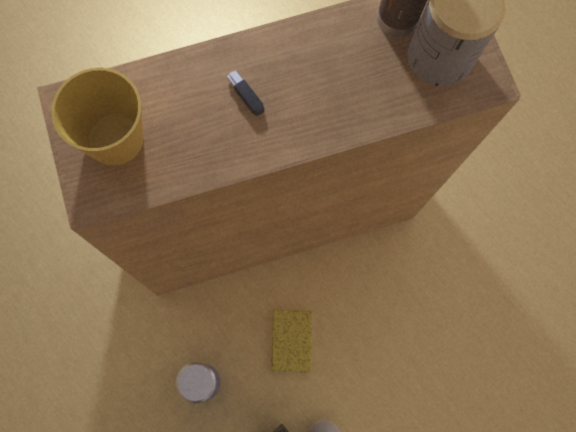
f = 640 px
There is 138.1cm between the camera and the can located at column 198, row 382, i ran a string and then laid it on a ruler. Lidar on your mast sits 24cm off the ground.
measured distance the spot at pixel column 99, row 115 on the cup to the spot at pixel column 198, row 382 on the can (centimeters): 68.3
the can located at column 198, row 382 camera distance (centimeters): 138.1
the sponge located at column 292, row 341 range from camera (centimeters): 152
